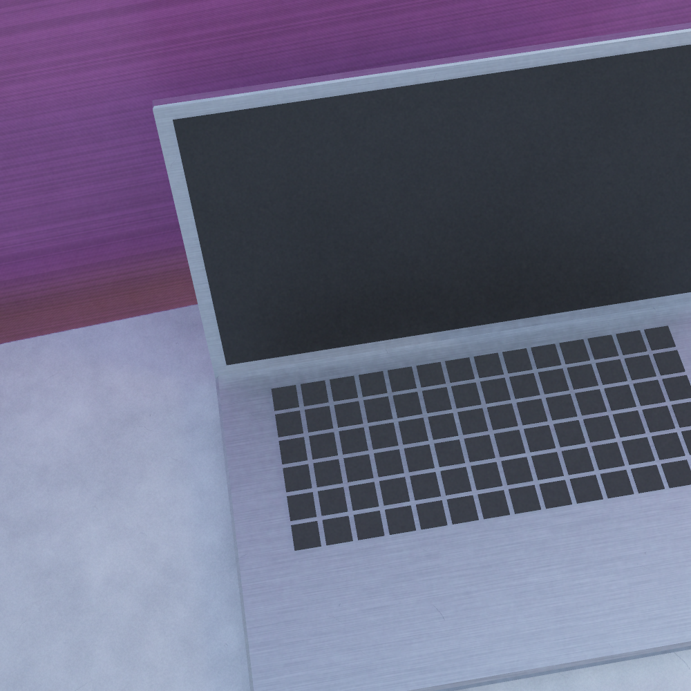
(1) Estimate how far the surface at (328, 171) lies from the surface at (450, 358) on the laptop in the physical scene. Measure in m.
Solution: 0.166 m.
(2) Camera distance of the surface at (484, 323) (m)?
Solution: 0.705 m.
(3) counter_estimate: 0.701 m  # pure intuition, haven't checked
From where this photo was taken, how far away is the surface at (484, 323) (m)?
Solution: 0.705 m.
